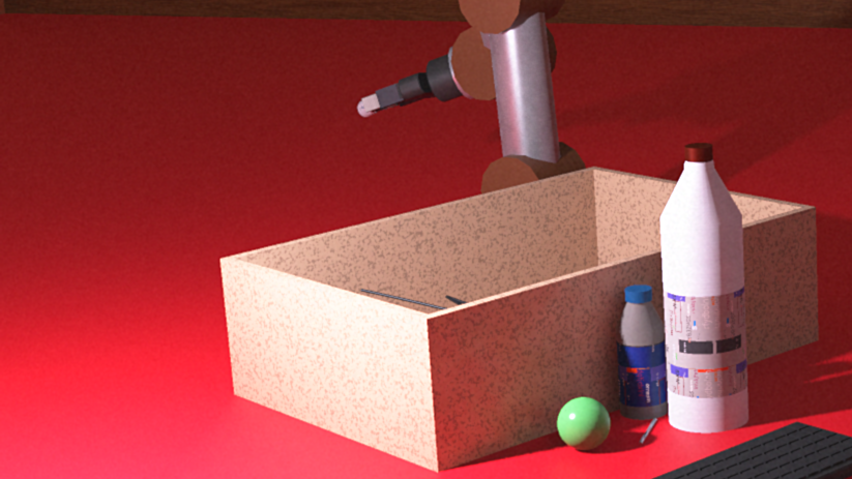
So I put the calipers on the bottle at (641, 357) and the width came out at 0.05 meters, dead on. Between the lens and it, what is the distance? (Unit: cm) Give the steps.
Actual size = 5.0 cm (as stated)
Edges: (617, 353), (664, 351)
Apparent size = √((664 - 617)² + (353 - 351)²) = 47 px
Focal length ≈ 2020 px
Distance = focal length × actual size / apparent size = 2020 × 5.0 / 47 = 214.9 cm
